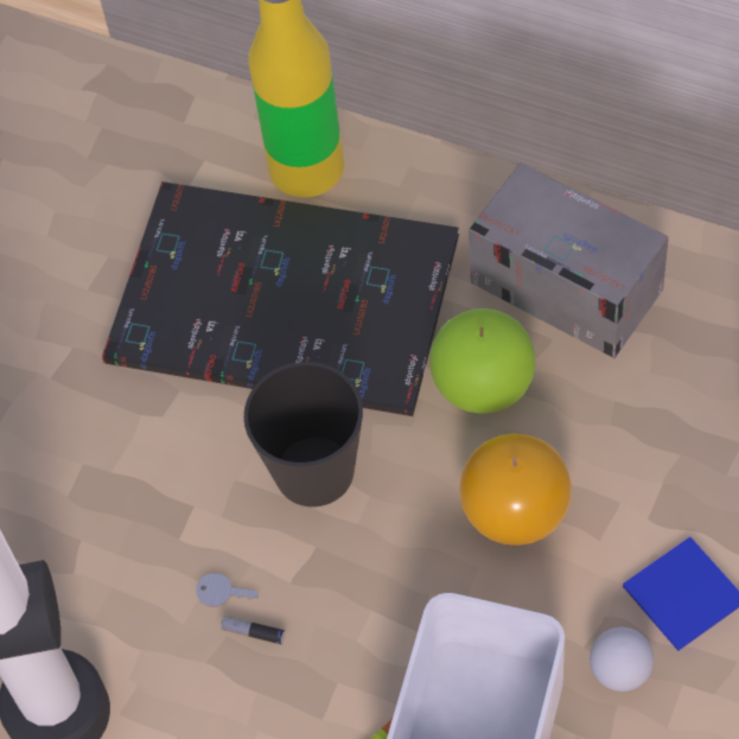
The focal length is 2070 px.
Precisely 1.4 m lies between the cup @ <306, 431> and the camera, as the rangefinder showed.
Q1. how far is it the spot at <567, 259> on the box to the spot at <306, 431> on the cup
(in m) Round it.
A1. Roughly 0.2 m

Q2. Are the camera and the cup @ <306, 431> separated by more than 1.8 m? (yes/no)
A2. No

